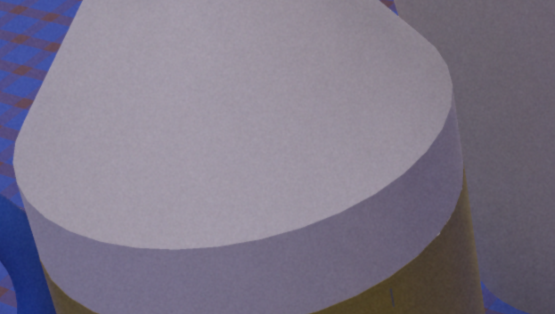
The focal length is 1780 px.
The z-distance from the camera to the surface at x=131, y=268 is 250 millimetres.
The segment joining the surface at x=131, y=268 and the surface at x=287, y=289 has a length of 22 millimetres.
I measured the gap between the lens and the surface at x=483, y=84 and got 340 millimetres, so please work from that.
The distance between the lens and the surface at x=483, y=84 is 340 millimetres.
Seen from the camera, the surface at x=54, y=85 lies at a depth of 261 millimetres.
